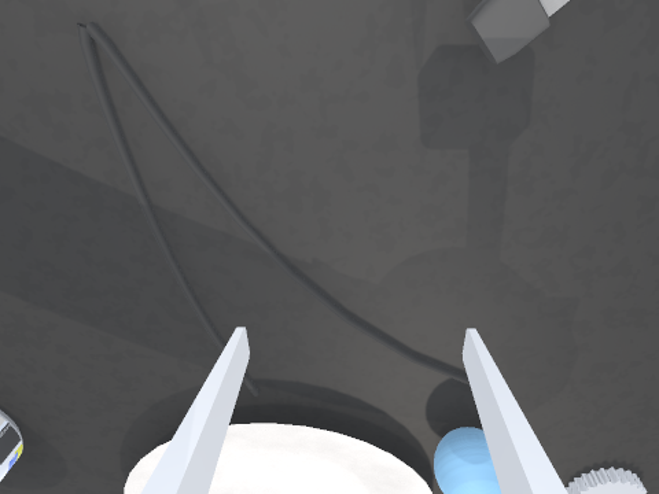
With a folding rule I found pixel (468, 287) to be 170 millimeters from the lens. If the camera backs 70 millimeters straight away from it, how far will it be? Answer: 240 millimeters
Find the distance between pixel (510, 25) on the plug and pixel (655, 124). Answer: around 67 millimeters
